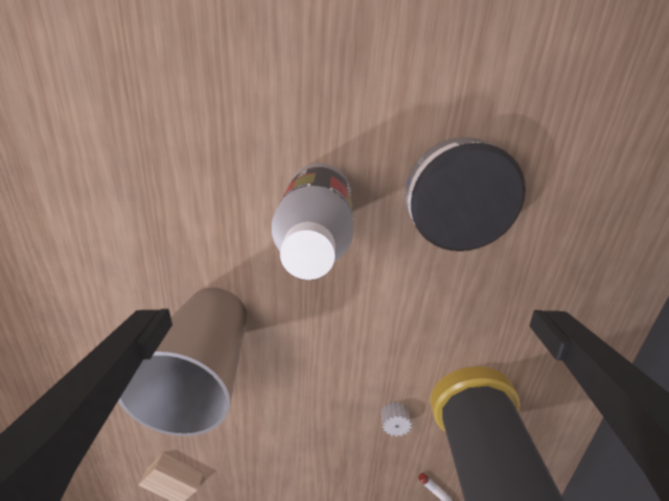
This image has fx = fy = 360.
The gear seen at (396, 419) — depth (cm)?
39.3
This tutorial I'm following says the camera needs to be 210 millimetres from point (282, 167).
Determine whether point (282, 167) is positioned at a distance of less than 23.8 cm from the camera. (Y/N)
N.
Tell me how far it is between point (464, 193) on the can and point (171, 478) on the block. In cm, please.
46.8
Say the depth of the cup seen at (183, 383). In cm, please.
31.9
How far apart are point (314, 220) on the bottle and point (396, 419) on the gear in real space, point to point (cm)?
28.2
